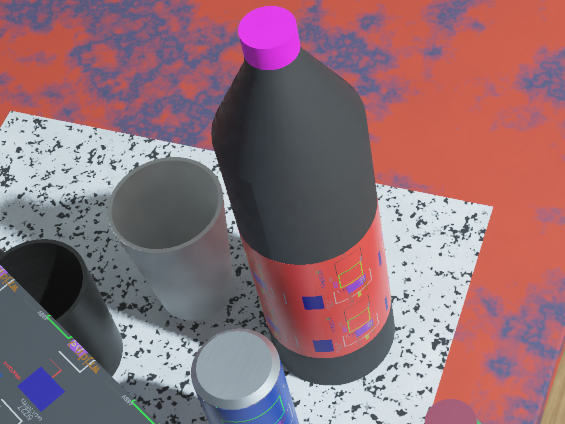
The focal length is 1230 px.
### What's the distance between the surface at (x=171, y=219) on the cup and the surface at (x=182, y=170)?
About 52 mm.

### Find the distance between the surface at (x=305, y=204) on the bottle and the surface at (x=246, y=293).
About 240 mm.

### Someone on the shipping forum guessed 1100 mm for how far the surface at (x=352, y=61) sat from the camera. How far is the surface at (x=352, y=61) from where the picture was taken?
About 1025 mm.

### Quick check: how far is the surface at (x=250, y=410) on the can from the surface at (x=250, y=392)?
About 12 mm.

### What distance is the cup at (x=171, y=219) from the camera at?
About 892 mm.

